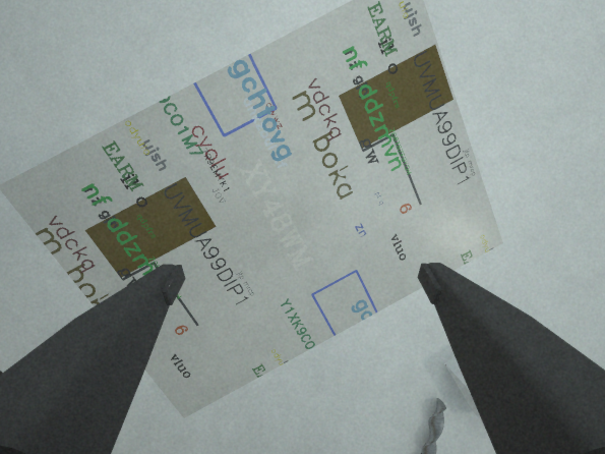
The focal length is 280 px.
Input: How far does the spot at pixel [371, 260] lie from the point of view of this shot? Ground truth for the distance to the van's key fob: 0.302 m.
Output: 0.221 m.
